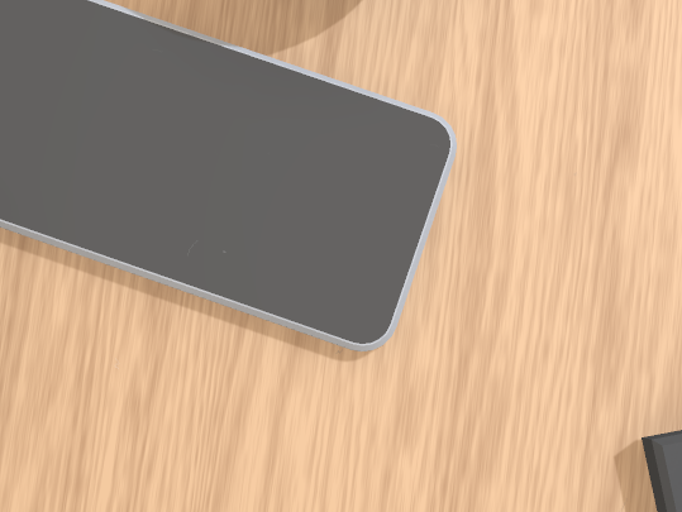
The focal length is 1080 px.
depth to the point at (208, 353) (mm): 313
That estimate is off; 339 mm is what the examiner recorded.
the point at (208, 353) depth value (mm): 339
